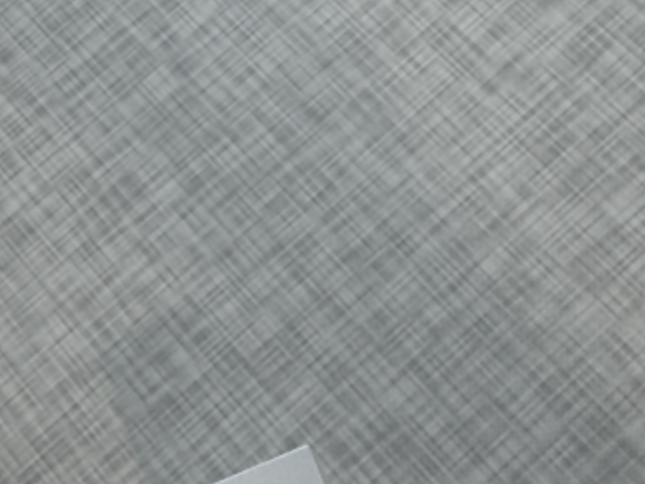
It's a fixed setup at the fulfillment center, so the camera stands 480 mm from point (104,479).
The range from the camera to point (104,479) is 480 mm.
